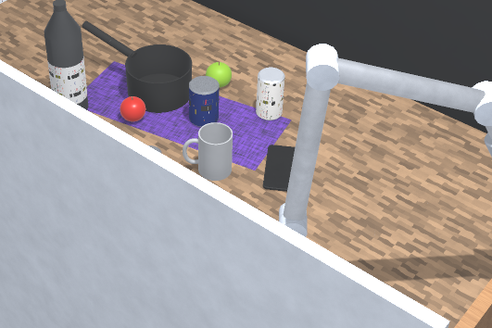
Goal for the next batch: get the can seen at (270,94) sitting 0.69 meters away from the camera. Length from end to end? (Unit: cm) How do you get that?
Distance from the camera ≈ 217.9 cm
Edges: (268, 120), (271, 68)
Size in pixels = √((271 - 268)² + (120 - 68)²) = 52 px
Focal length ≈ 880 px
Actual size = distance from the camera × size in pixels / focal length = 217.9 × 52 / 880 = 12.9 cm
